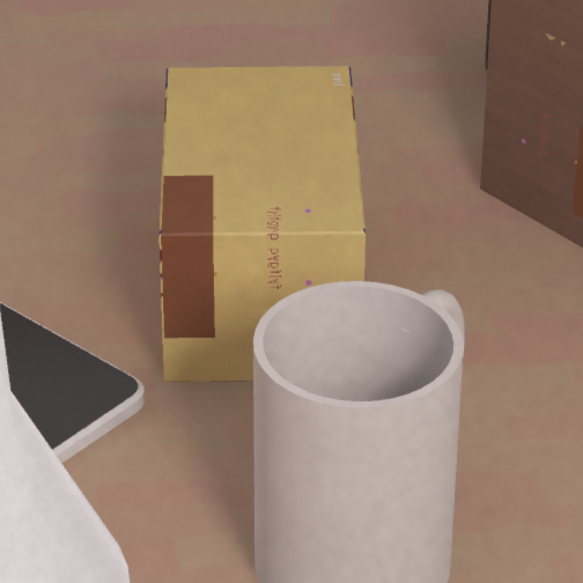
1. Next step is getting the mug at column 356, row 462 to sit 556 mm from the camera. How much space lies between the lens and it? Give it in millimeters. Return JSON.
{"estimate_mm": 704}
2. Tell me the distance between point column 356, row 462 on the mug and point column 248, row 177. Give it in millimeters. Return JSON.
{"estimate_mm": 171}
